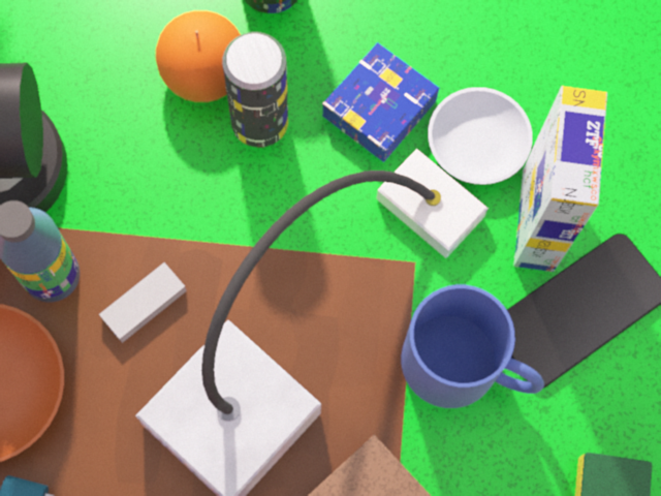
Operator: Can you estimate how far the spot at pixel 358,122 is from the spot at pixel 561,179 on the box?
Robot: 23.9 centimetres
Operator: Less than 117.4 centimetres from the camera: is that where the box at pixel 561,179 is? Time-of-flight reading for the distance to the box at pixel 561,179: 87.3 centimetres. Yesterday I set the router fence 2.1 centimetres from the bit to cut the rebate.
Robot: Yep
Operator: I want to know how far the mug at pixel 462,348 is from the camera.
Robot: 100.1 centimetres
